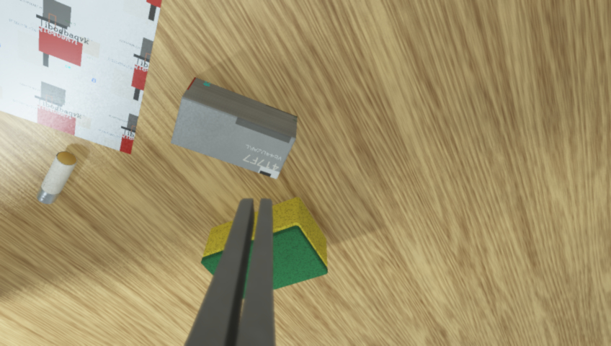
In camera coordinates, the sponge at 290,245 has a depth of 28.8 centimetres.
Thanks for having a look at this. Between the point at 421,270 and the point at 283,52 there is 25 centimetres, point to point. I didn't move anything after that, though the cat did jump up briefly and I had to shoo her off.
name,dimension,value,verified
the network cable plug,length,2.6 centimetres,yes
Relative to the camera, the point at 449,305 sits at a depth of 40 centimetres.
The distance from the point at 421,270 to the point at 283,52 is 25 centimetres.
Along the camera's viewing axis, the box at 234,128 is 23.7 centimetres out.
